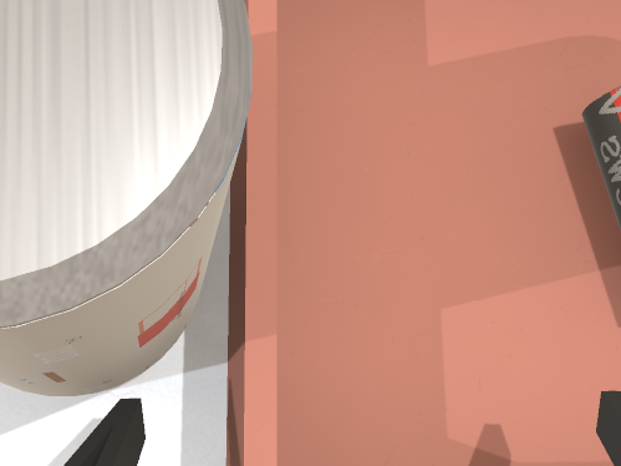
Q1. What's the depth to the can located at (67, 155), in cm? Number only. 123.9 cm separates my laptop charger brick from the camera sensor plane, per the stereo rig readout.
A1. 8.3

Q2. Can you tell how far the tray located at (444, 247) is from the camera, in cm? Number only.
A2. 21.8

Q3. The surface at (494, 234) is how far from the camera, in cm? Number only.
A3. 22.1

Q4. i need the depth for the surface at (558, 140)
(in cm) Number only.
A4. 23.4

